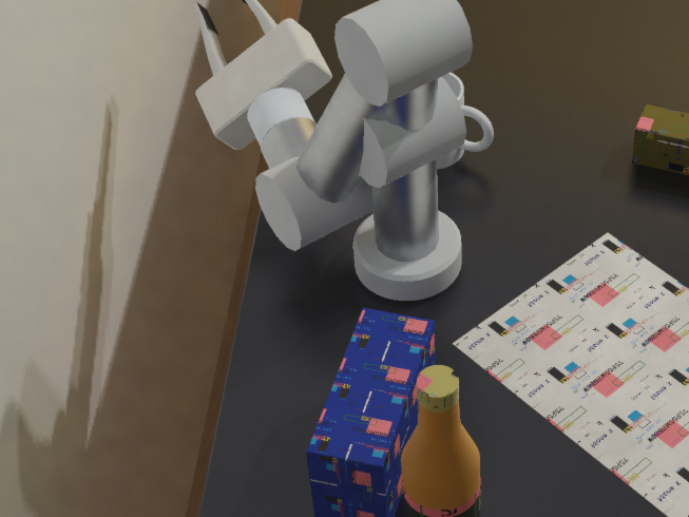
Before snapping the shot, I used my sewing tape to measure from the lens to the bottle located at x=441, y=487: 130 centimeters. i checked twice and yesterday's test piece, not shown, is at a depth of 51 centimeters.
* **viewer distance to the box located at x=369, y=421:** 142 centimeters
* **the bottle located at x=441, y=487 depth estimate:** 130 centimeters
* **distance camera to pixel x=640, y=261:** 169 centimeters
